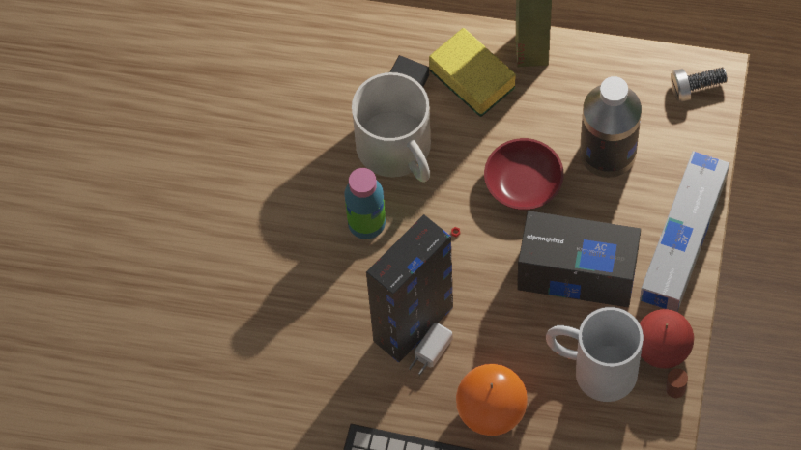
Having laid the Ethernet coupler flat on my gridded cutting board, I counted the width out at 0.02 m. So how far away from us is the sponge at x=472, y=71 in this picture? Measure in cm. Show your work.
Physical size ≈ 9.3 cm
Opposite edges: (443, 45), (501, 99)
Size in the image = √((501 - 443)² + (99 - 45)²) = 79 px
Focal length ≈ 2450 px
Distance = focal length · physical size / size in the image = 2450 · 9.3 / 79 = 288.4 cm
